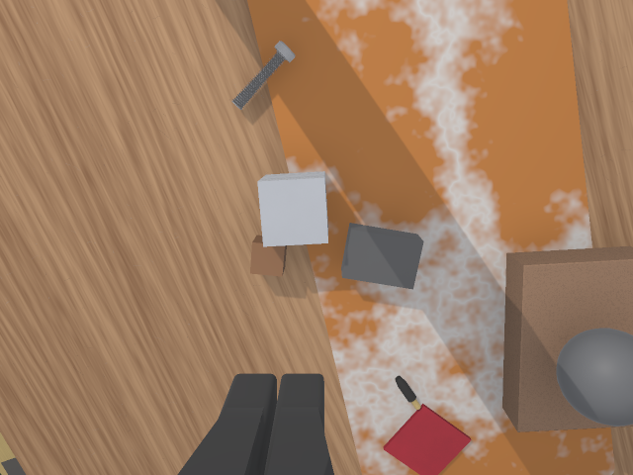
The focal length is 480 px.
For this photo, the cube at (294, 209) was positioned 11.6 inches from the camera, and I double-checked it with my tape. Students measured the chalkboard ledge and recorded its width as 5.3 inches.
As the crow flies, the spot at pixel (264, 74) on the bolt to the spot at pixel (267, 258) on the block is 4.7 inches.
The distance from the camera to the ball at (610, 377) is 10.6 inches.
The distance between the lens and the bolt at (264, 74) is 12.1 inches.
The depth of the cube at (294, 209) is 11.6 inches.
